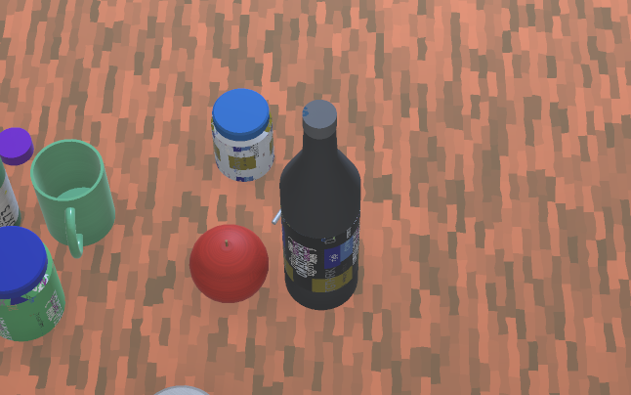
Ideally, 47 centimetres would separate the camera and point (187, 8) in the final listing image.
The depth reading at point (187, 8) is 167 centimetres.
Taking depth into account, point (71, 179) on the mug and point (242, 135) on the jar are 20 centimetres apart.
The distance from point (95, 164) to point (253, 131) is 17 centimetres.
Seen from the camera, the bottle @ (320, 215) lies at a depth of 130 centimetres.
